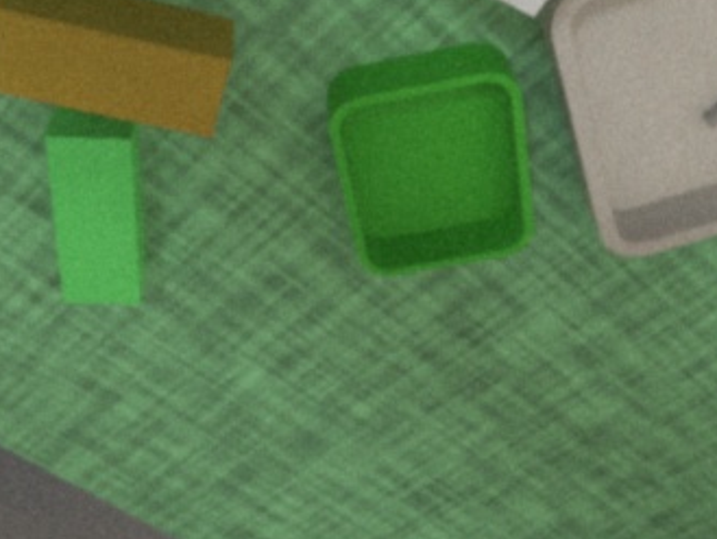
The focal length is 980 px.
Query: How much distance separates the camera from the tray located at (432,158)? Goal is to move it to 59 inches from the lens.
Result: 16.6 inches
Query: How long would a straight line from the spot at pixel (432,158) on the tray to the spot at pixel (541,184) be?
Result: 2.1 inches
